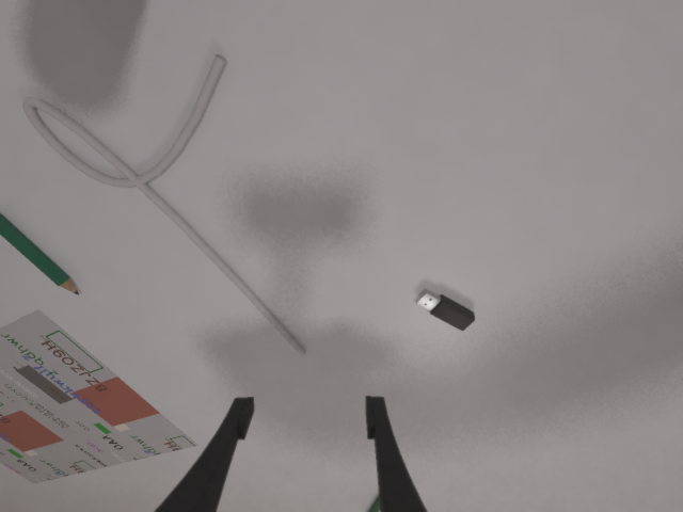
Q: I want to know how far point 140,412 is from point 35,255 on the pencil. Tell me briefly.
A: Straight-line distance, point 35,255 on the pencil to point 140,412: 7.8 inches.
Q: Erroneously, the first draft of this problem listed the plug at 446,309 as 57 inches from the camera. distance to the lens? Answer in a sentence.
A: The z-distance from the camera to the plug at 446,309 is 11.4 inches.
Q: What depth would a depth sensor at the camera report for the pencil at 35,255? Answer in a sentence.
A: The range from the camera to the pencil at 35,255 is 12.3 inches.
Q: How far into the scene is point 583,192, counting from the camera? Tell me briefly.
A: The camera sees point 583,192 at a depth of 9.4 inches.
